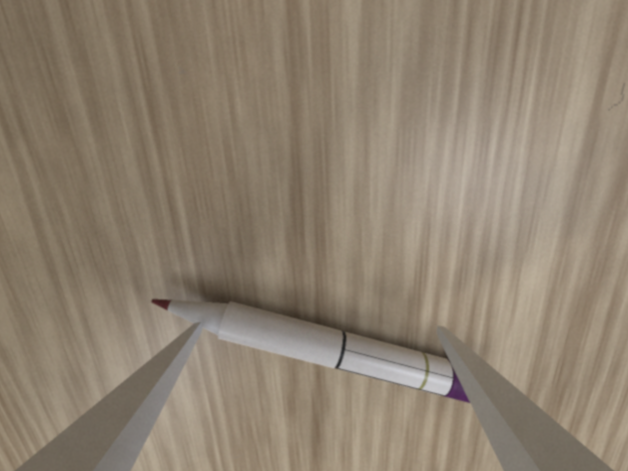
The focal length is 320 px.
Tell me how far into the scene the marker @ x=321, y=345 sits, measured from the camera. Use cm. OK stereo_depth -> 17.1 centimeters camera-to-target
17.1cm
